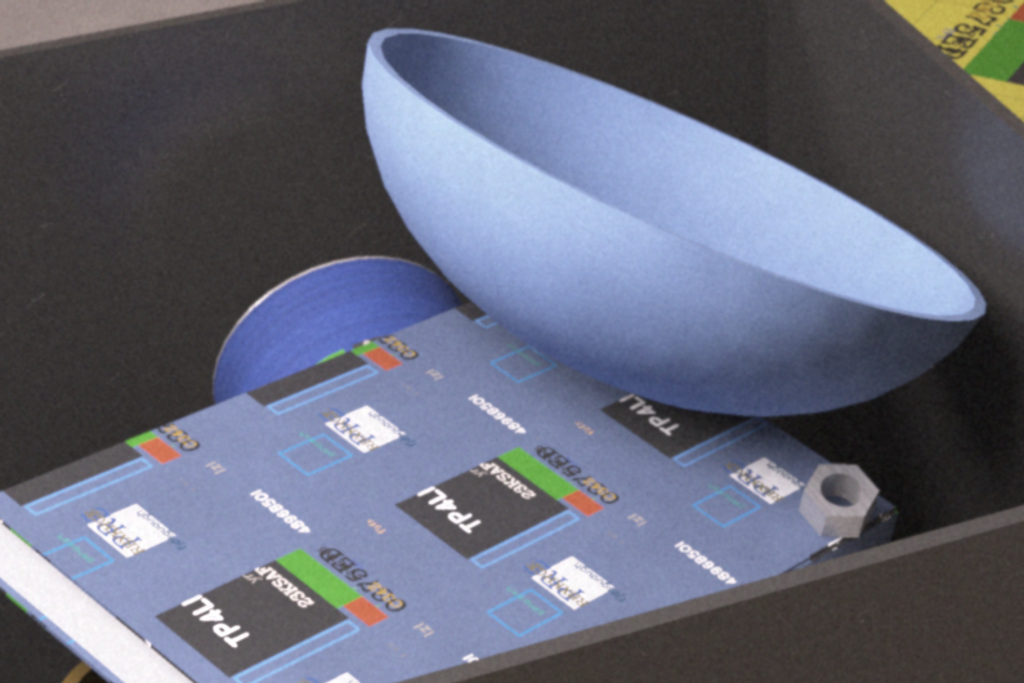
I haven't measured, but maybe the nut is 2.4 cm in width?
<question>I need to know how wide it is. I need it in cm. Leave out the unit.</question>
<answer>1.7</answer>
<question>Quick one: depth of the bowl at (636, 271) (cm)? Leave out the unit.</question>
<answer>58.9</answer>
